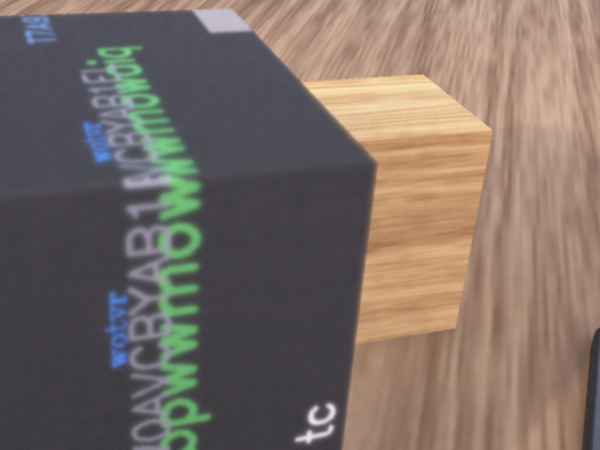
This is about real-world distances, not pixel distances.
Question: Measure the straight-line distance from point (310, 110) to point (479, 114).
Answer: around 366mm

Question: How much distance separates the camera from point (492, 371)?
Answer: around 302mm

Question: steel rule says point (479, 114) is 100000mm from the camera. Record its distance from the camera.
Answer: I think there's been a mix-up: it looks like 500mm, not 100000mm.

